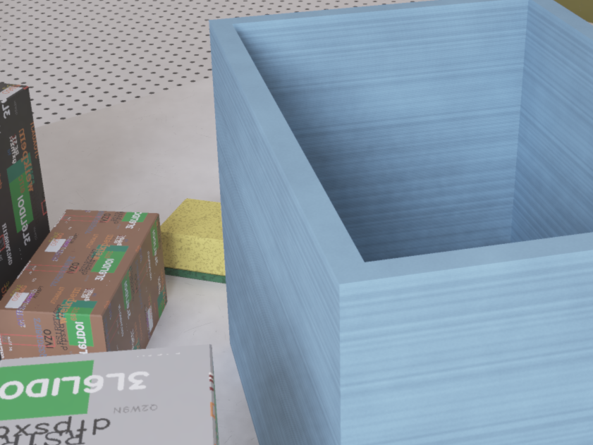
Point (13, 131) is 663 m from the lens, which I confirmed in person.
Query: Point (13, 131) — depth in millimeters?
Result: That 663 m doesn't fit this picture. I'd estimate 663 millimeters.
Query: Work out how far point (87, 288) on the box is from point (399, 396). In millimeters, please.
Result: 310 millimeters
